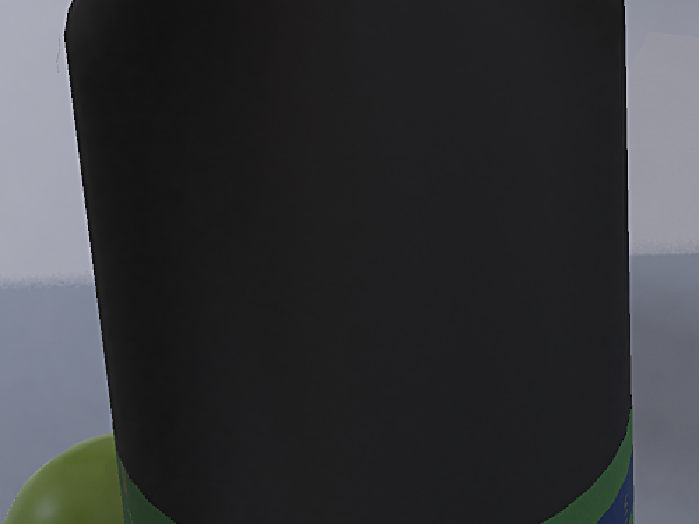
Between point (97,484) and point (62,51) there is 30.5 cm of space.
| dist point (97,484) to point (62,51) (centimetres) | 30.5 |
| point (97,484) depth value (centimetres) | 84.3 |
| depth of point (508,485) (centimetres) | 63.9 |
